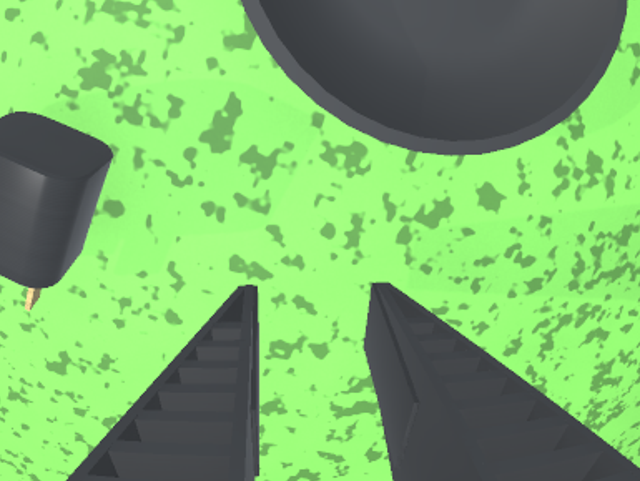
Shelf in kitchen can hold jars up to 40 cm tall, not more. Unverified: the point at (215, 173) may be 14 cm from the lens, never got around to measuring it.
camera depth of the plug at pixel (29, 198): 7 cm
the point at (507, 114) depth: 9 cm
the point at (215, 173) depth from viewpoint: 11 cm
